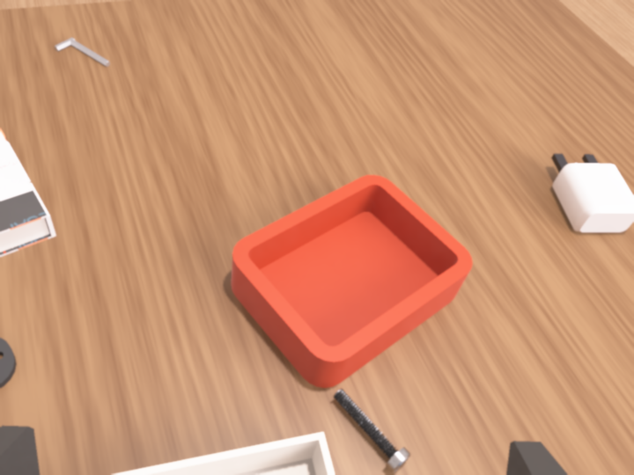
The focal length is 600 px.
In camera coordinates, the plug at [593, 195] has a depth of 34.9 cm.
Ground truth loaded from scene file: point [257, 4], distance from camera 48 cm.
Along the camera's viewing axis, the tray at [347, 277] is 31.6 cm out.
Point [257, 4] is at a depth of 48 cm.
